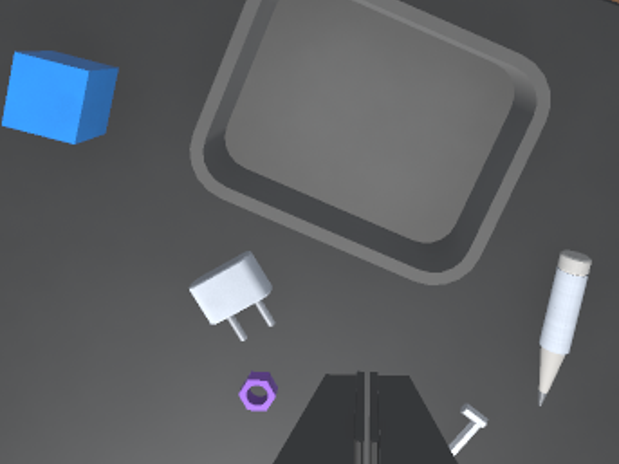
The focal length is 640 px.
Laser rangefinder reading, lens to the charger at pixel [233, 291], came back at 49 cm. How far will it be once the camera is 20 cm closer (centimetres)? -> 29 cm
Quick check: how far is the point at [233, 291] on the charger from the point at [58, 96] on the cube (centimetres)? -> 18.3 cm
